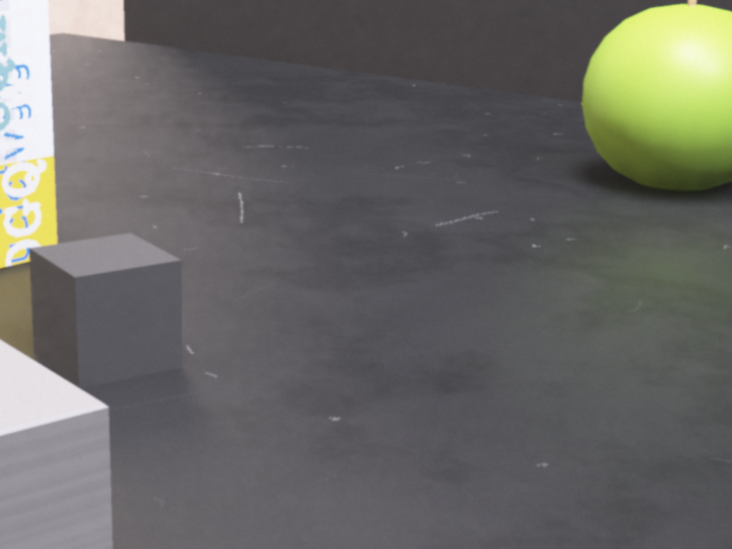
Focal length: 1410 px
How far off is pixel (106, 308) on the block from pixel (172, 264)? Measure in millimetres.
17 millimeters.
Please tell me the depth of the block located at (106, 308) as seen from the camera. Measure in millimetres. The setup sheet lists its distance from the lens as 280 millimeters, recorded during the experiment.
280 millimeters.
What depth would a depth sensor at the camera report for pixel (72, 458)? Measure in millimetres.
133 millimeters.
